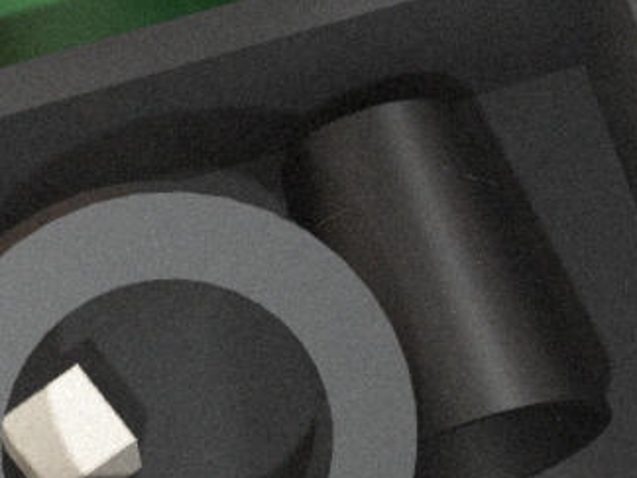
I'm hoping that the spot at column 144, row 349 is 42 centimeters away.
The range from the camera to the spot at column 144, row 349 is 78.2 centimeters.
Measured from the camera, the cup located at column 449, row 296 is 71.7 centimeters away.
